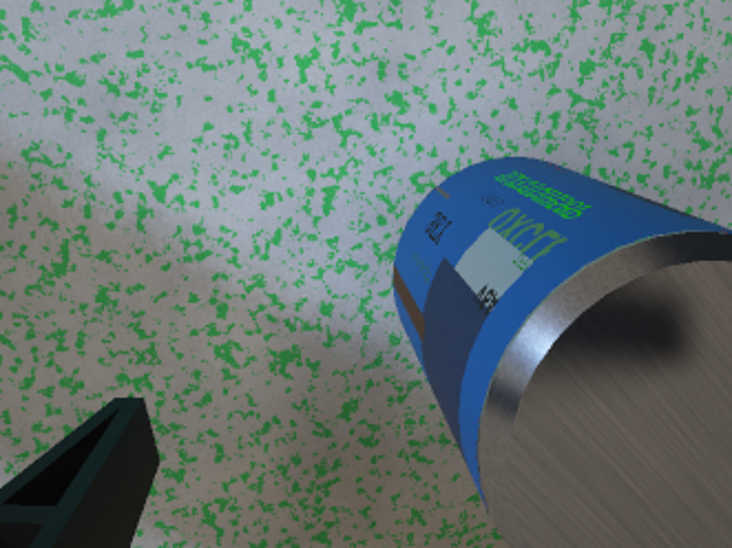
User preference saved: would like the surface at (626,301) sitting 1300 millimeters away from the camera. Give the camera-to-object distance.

115 millimeters

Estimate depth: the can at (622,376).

119 millimeters

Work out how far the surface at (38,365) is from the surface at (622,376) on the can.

172 millimeters

